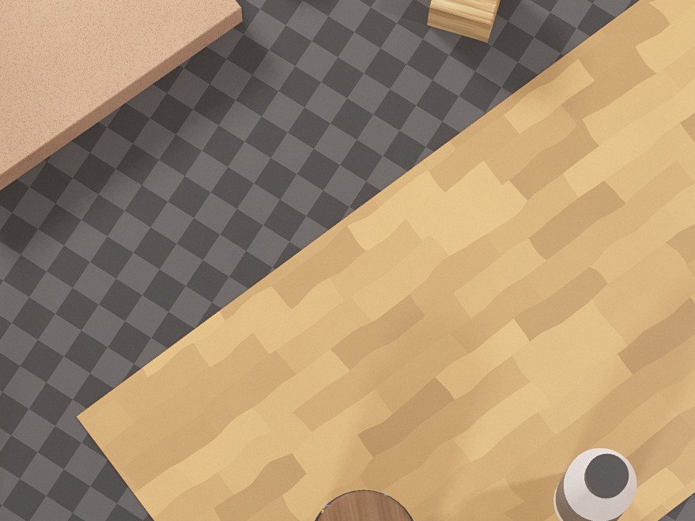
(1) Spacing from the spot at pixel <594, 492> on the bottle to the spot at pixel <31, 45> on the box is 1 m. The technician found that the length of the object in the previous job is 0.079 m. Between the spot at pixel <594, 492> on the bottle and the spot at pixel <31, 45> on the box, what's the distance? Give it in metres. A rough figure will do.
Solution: 1
